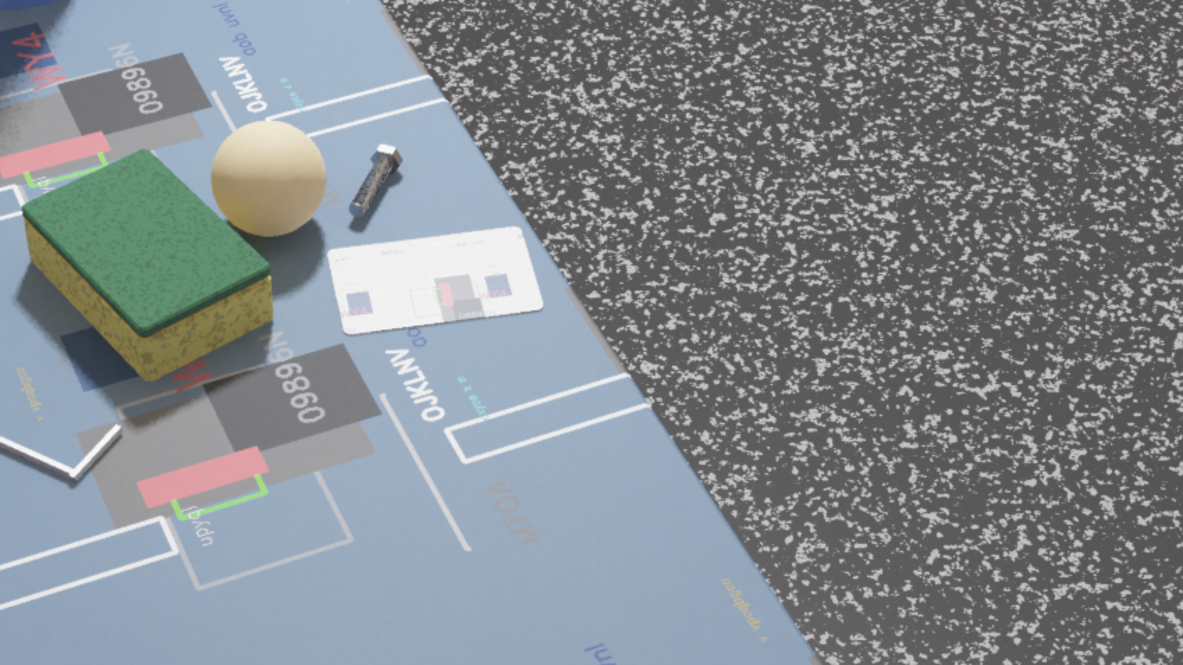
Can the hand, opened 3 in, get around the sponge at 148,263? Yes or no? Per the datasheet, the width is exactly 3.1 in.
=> no
